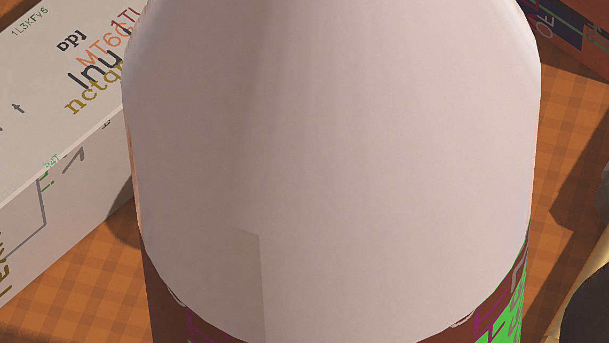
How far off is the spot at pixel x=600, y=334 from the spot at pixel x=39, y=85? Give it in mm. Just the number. 189
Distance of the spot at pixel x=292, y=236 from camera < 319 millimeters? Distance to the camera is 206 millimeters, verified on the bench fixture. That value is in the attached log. Yes
